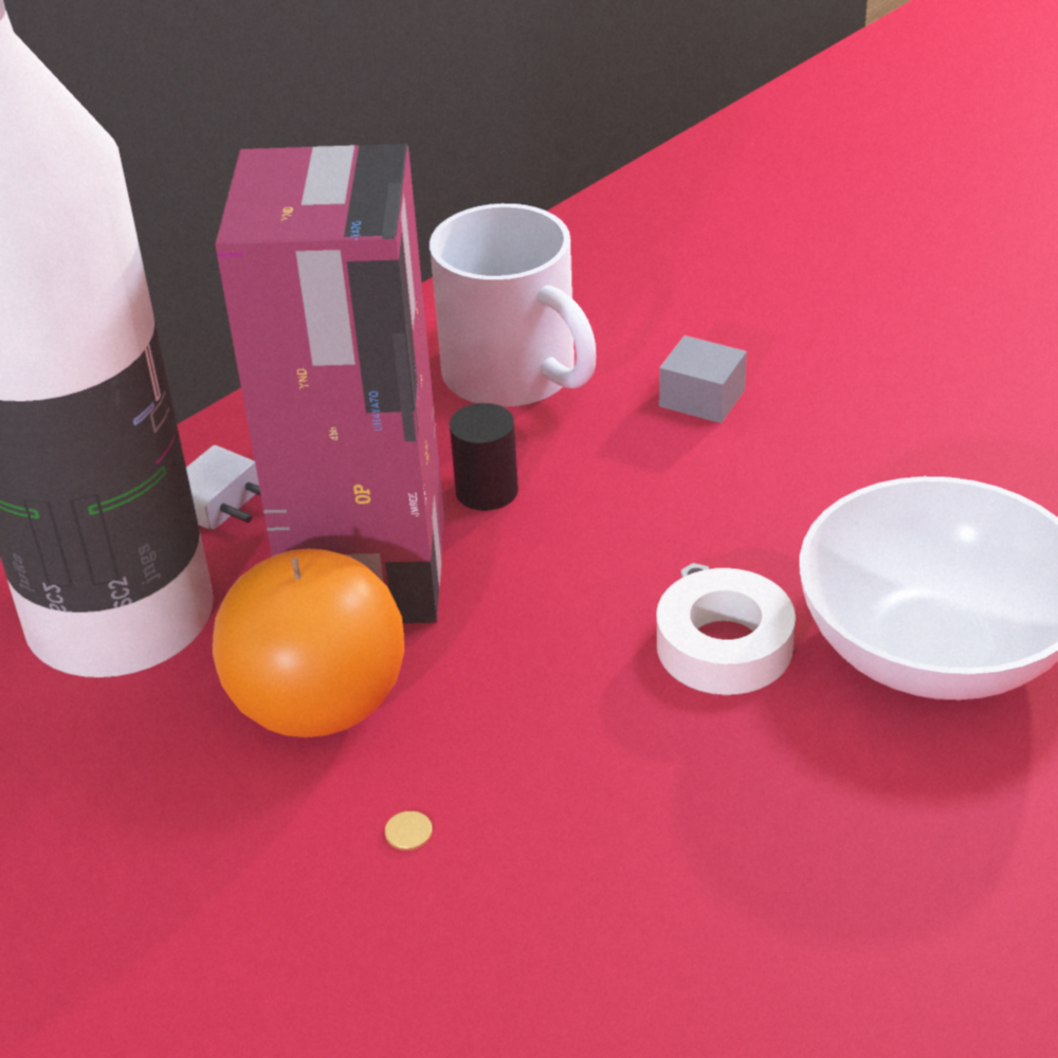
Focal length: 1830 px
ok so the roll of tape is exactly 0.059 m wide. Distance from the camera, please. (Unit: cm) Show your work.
True span = 5.9 cm (from the question)
Endpoints: (657, 631), (794, 631)
Span in the image = 794 - 657 = 137 px
Depth = focal length * true span / span in the image = 1830 * 5.9 / 137 = 78.8 cm
